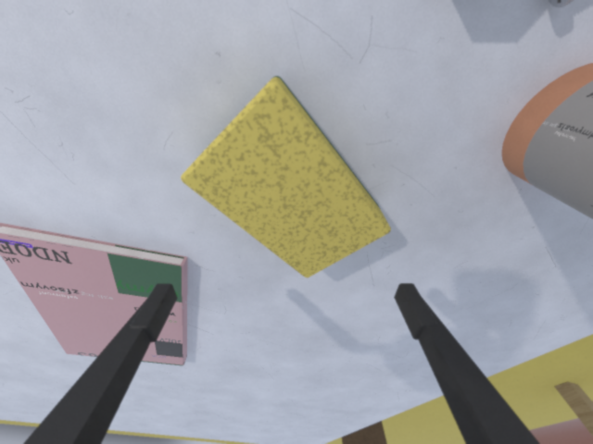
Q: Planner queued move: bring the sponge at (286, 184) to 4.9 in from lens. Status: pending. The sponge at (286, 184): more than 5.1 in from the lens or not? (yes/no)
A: no
